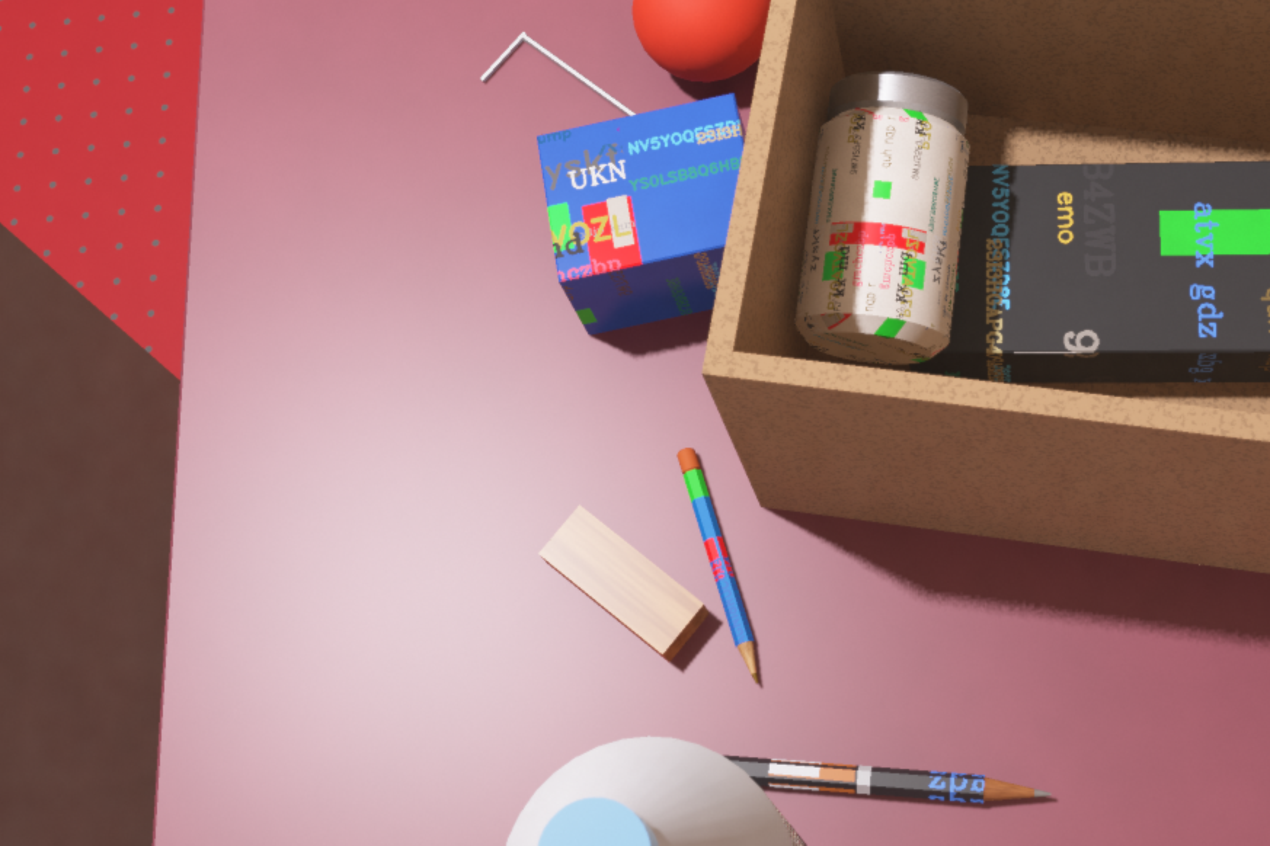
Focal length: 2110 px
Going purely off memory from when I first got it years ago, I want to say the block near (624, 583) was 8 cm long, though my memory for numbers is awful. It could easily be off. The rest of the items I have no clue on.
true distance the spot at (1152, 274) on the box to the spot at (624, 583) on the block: 25 cm
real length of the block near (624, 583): 7 cm
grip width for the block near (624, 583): 3 cm
